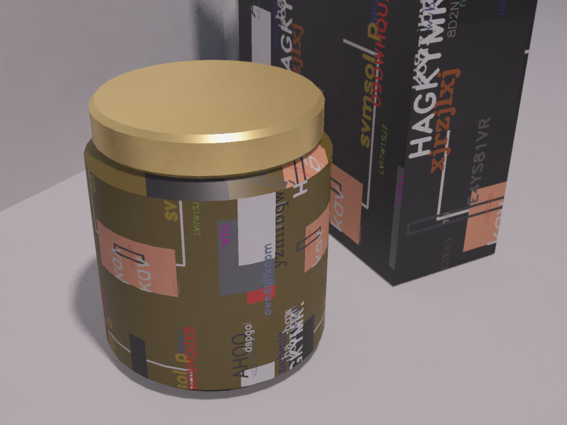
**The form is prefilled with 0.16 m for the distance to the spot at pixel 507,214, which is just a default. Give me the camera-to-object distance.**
0.4 m.

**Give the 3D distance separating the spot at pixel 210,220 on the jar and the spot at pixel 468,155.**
0.141 m.

